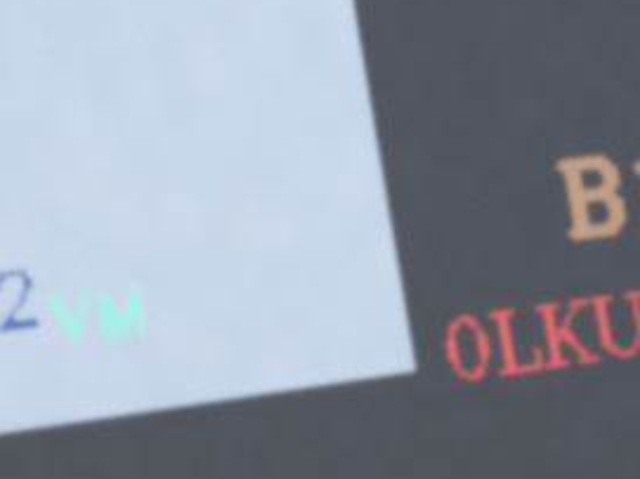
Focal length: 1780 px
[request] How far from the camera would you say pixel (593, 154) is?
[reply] 100 millimetres
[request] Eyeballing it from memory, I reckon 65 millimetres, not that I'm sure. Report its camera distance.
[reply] 100 millimetres
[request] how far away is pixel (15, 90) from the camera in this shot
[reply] 92 millimetres
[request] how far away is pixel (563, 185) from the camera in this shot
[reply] 99 millimetres
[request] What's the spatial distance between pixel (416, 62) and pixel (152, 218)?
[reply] 17 millimetres
